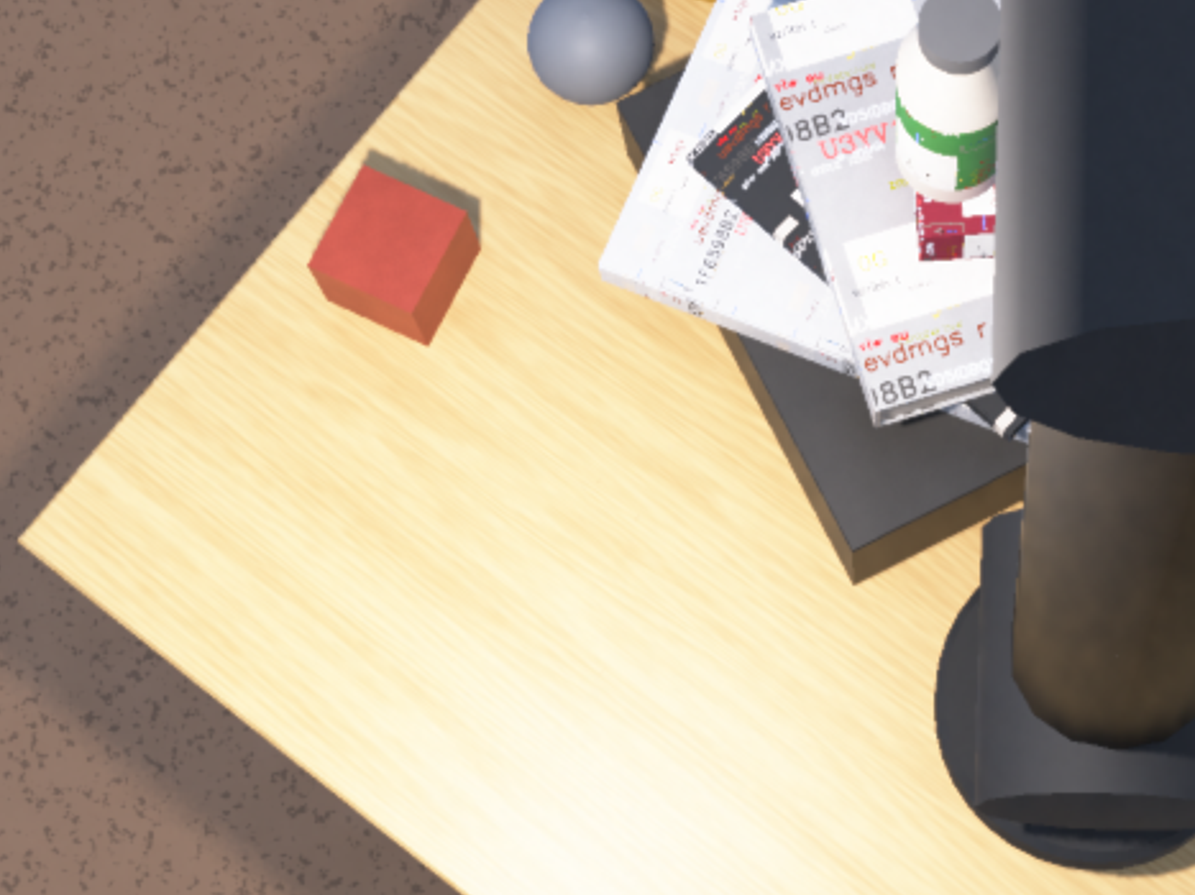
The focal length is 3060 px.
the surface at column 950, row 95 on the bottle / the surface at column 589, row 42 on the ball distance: 27.7 centimeters.
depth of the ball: 133.7 centimeters.
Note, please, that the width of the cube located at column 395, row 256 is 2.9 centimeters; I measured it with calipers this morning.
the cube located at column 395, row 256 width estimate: 2.9 centimeters.
